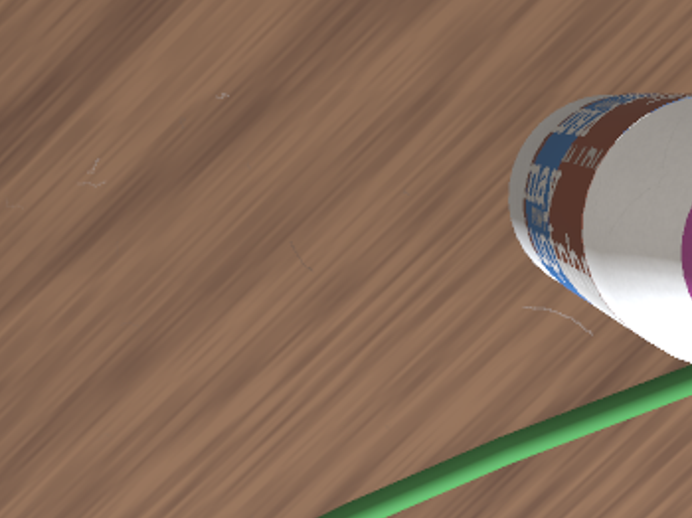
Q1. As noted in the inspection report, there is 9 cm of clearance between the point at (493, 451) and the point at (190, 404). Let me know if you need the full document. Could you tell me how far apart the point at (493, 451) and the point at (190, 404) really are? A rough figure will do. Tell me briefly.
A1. Straight line: 9 cm.

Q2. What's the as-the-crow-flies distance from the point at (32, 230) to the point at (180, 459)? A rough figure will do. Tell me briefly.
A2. 8 cm

